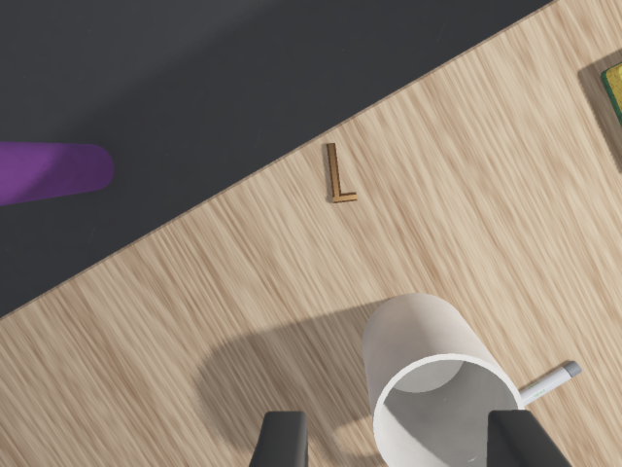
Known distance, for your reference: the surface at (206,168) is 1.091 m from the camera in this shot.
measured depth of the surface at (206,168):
1.091 m
